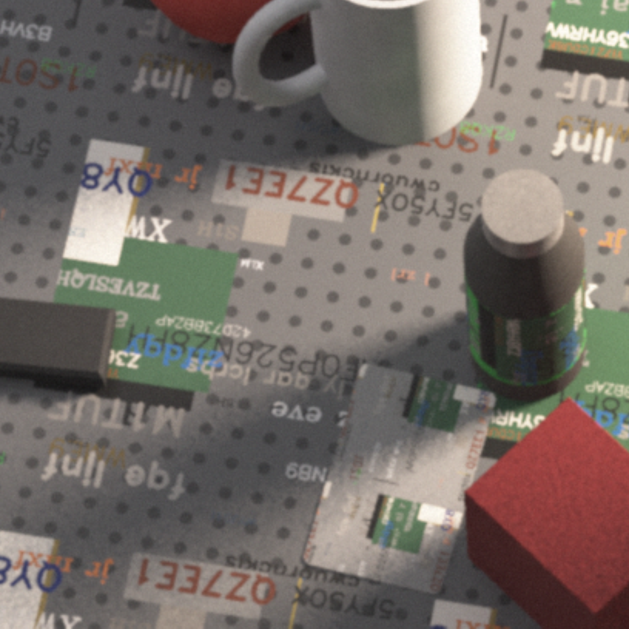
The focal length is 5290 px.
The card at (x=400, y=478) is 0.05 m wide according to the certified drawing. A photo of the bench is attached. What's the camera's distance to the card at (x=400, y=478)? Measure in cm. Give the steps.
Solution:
Physical span ≈ 5.0 cm (from the question)
Edges: (333, 459), (463, 497)
Apparent span = √((463 - 333)² + (497 - 459)²) = 135 px
Depth = focal length · physical span / apparent span = 5290 · 5.0 / 135 = 195.9 cm
